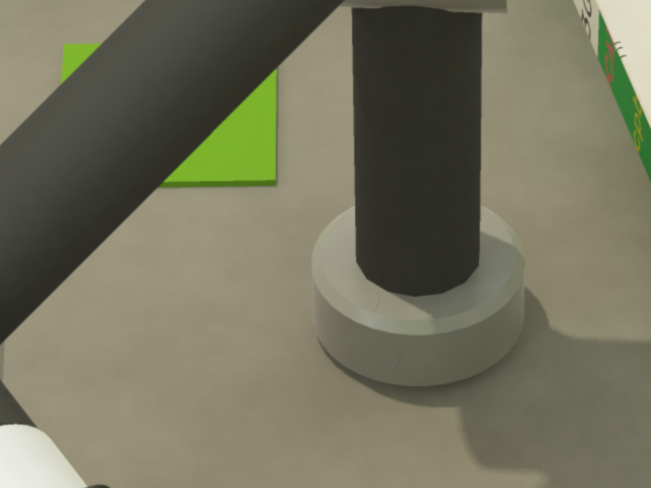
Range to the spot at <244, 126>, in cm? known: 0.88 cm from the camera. 0.88 cm can't be right. It looks like about 172 cm.
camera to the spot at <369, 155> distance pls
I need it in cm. The camera is 156 cm from the spot at <369, 155>.
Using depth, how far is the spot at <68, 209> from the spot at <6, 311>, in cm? About 4 cm apart.
